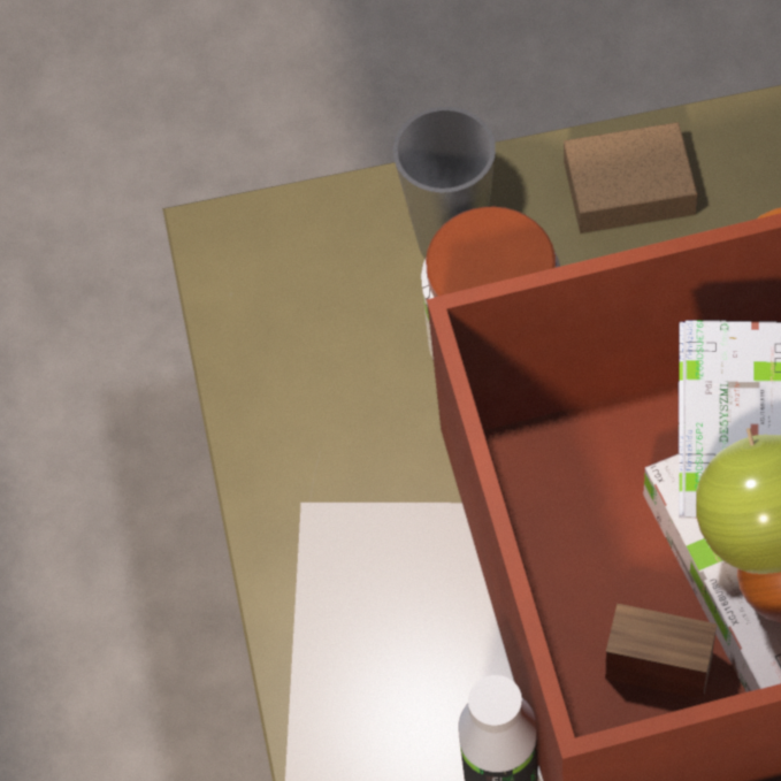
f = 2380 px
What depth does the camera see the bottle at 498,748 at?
136 centimeters
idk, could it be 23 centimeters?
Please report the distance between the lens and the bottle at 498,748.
136 centimeters
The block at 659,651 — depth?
145 centimeters
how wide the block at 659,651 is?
6 centimeters
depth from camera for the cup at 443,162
159 centimeters
